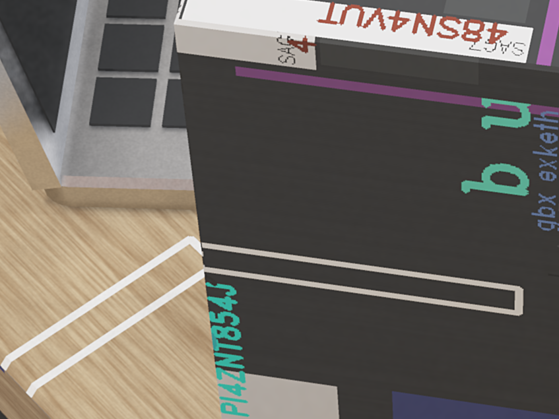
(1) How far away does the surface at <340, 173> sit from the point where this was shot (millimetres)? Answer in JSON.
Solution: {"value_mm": 588}
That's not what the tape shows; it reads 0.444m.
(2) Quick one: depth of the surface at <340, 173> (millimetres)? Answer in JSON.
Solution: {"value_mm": 444}
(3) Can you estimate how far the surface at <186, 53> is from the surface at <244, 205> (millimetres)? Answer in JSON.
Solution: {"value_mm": 35}
